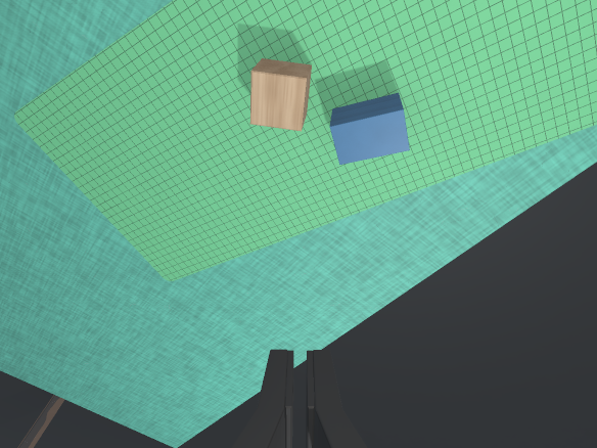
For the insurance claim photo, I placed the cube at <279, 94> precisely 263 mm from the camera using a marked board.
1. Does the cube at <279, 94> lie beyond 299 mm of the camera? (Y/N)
N
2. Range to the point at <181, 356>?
524 mm from the camera.
